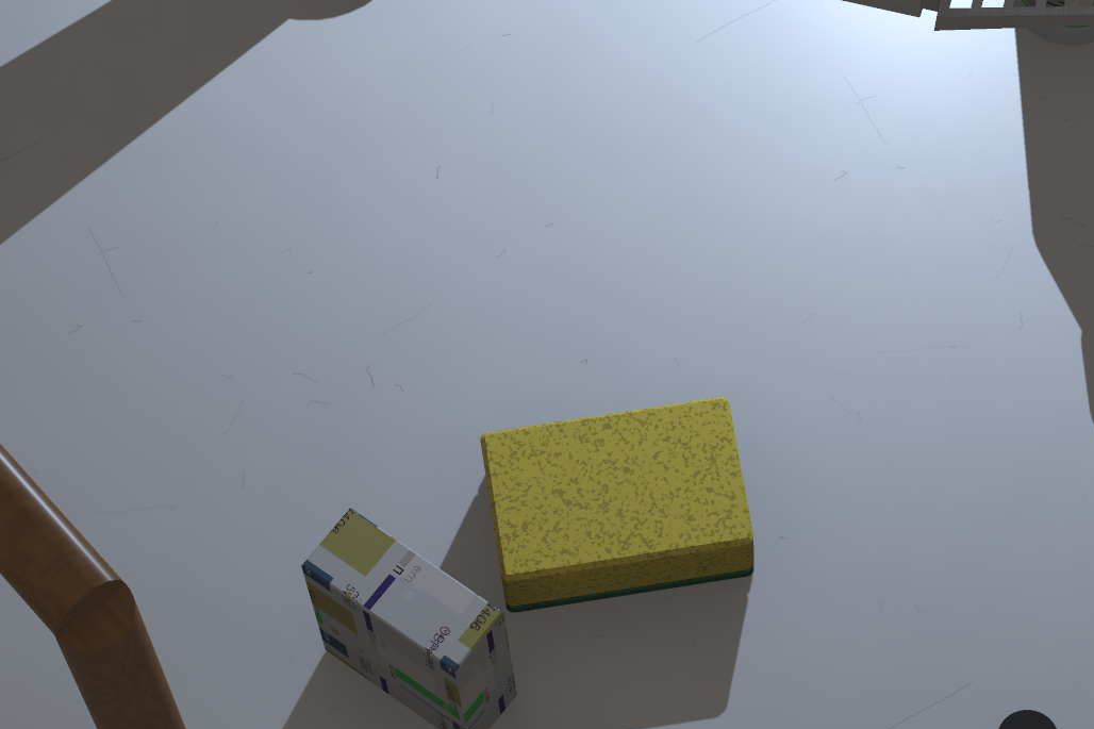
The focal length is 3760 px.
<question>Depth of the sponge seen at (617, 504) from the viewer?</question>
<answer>About 1.49 metres.</answer>
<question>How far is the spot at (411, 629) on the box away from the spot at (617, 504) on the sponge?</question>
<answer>About 0.12 metres.</answer>
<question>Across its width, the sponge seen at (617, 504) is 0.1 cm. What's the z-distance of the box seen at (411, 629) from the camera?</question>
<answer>About 1.41 metres.</answer>
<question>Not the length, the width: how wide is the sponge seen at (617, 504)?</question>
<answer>I think there's been a mix-up: it looks like 0.1 metres, not 0.1 cm.</answer>
